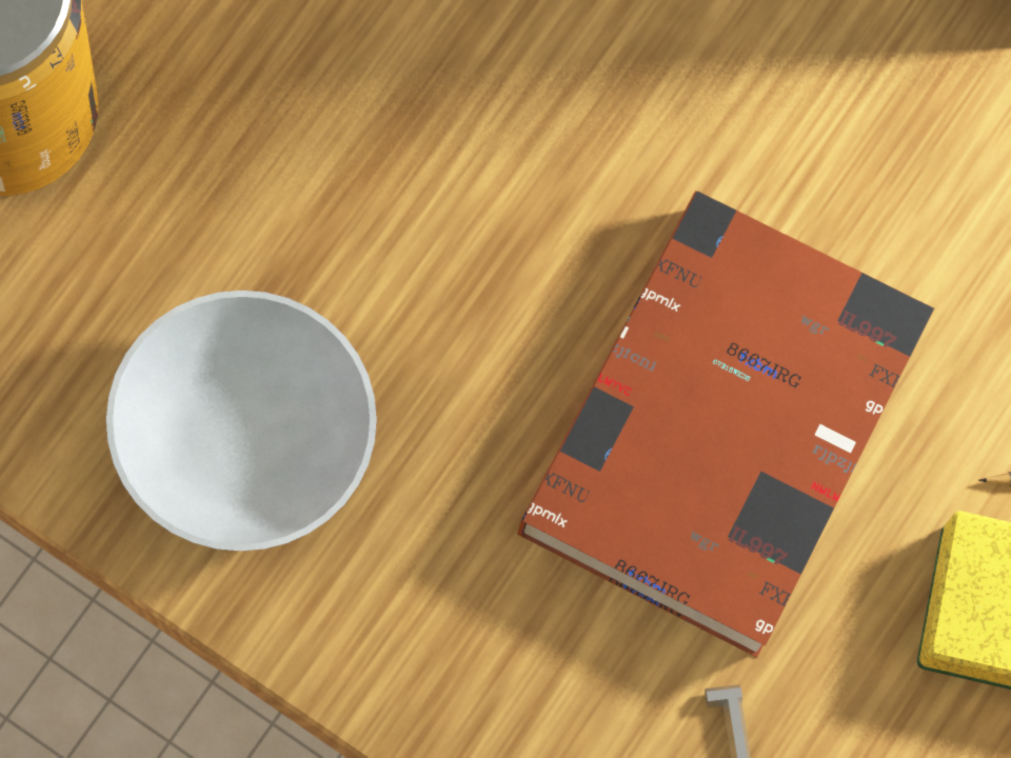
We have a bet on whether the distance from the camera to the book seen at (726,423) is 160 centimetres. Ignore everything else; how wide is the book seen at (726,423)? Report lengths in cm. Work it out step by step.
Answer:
Depth ≈ 144.6 cm
Edges: (604, 362), (846, 483)
Span in pixels = √((846 − 604)² + (483 − 362)²) = 271 px
Focal length ≈ 3200 px
Actual span = depth × span in pixels / focal length = 144.6 × 271 / 3200 = 12.2 cm
